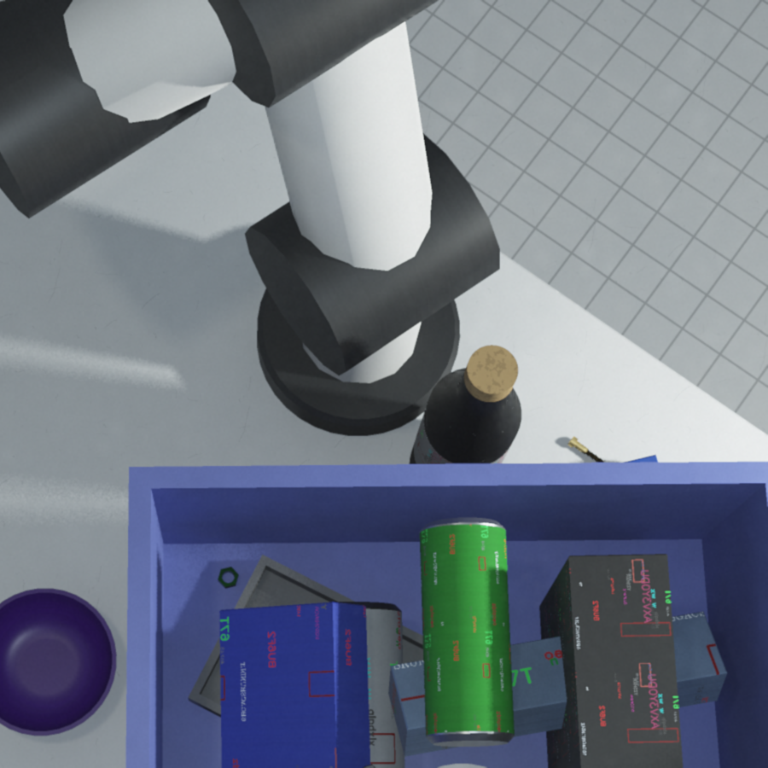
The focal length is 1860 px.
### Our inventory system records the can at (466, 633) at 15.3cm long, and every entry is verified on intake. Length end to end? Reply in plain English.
15.3cm.

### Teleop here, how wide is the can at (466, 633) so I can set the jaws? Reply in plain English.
5.9cm

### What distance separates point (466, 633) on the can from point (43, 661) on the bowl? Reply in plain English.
It comes to 35.2cm.

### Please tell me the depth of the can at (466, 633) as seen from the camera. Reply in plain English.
125.2cm.

